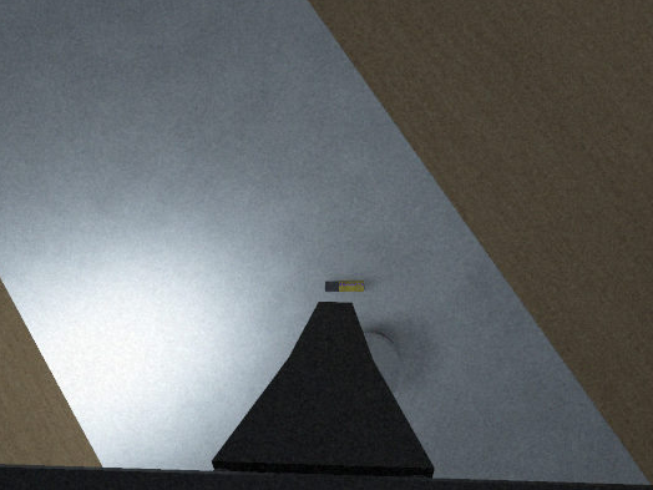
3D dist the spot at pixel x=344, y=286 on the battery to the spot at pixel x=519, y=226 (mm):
1012
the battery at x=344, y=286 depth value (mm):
395
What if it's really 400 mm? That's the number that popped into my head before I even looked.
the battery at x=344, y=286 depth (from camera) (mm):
395
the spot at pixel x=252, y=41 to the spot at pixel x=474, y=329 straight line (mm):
500
